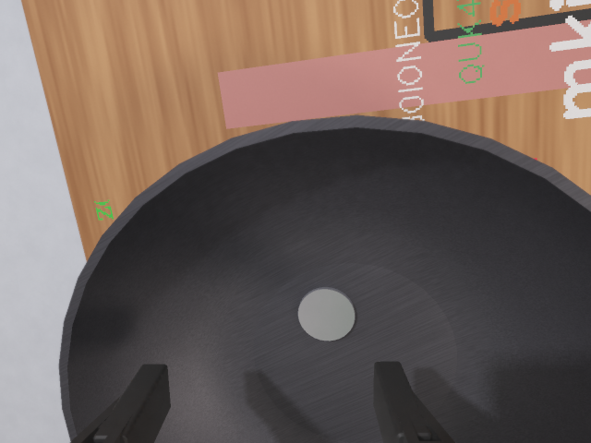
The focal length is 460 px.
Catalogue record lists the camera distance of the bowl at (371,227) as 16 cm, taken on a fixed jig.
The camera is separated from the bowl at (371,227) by 16 cm.
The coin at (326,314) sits 17.2 cm from the camera.
